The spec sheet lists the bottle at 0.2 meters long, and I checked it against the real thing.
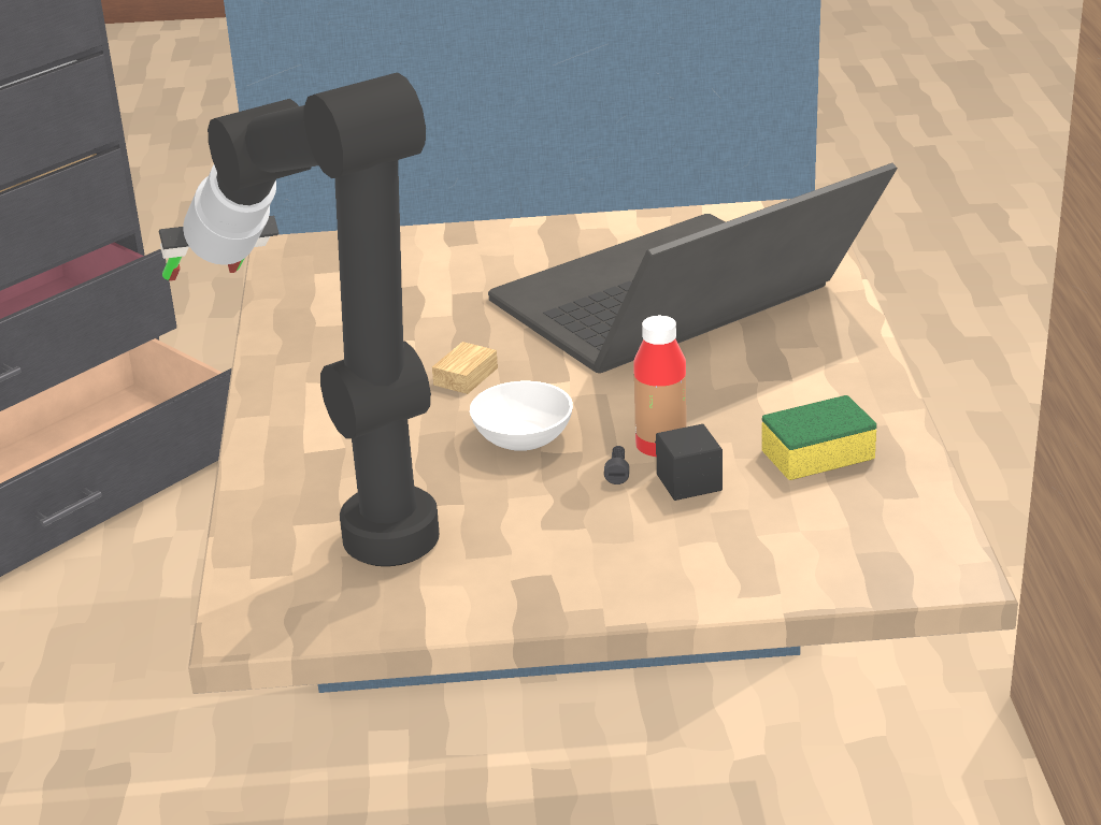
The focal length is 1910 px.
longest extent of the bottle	0.2 meters
